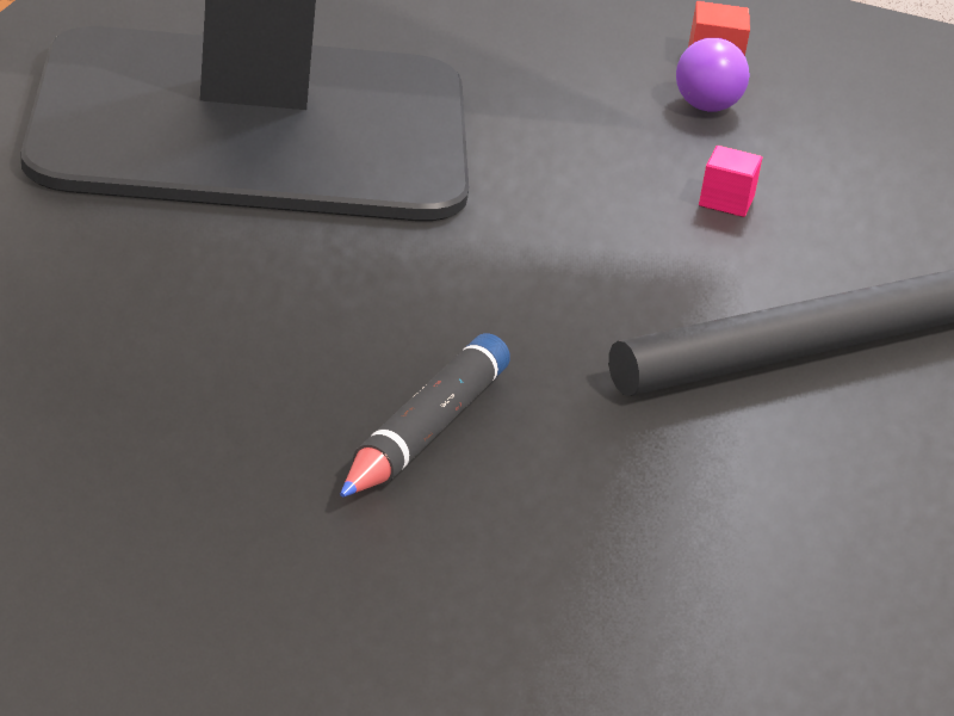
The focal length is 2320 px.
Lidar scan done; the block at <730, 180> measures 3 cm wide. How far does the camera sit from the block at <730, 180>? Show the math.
Real size = 3.0 cm, as given
Edges: (705, 174), (755, 187)
Size in the image = sqrt((755 - 705)**2 + (187 - 174)**2) = 52 px
Depth = focal length * real size / size in the image = 2320 * 3.0 / 52 = 133.8 cm
